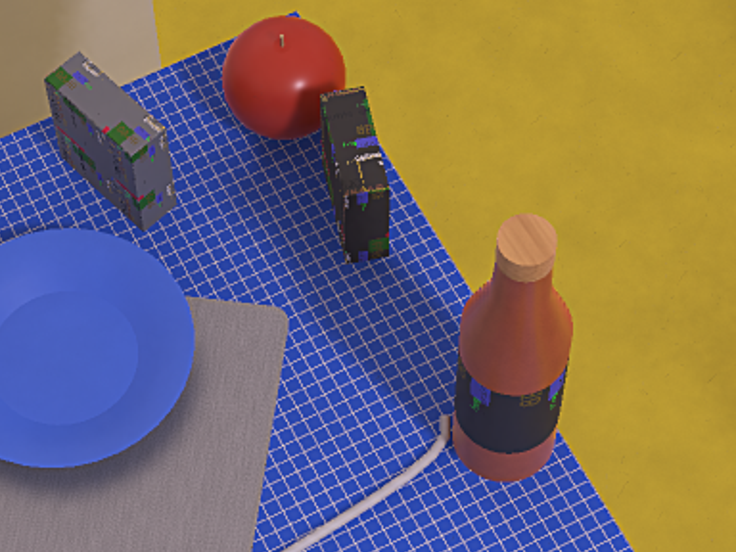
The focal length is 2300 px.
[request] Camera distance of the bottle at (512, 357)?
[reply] The depth is 1.21m.
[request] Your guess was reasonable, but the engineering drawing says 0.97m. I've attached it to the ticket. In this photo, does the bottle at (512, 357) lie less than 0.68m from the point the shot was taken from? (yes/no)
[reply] No
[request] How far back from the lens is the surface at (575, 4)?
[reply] Depth: 1.8m.
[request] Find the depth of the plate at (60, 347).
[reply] The camera is 1.1m from the plate at (60, 347).
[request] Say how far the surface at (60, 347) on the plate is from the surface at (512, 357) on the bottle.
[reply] Straight line: 0.25m.
